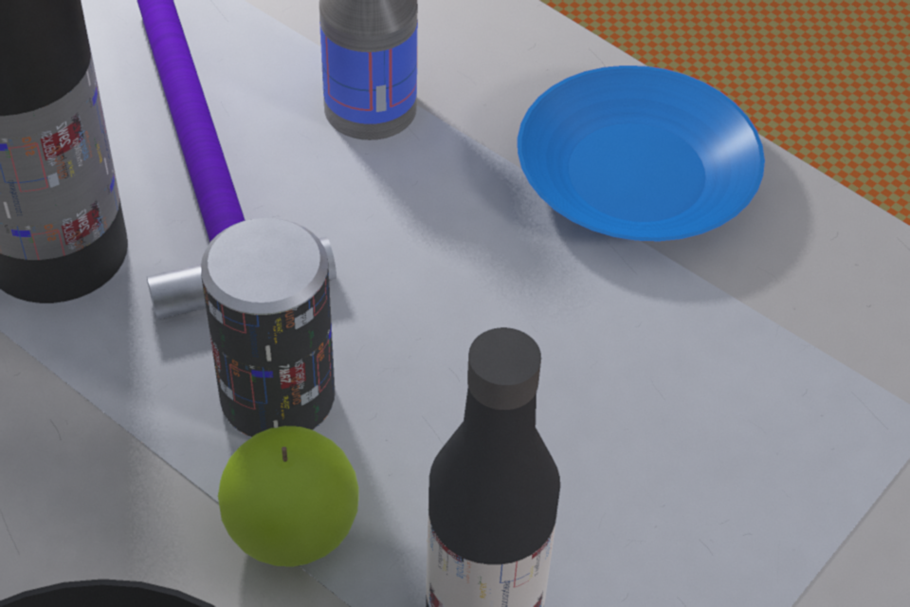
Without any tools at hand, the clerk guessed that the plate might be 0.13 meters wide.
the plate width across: 0.158 meters
